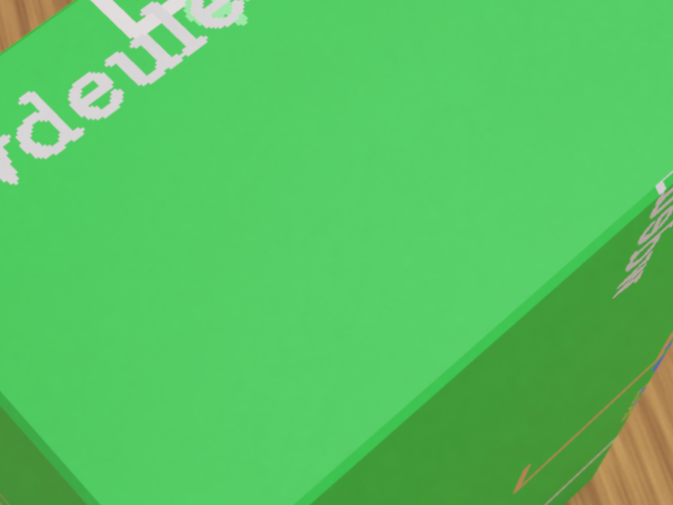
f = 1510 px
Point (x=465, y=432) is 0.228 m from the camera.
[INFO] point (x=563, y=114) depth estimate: 0.21 m
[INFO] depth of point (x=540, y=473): 0.328 m
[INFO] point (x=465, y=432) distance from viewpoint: 0.228 m
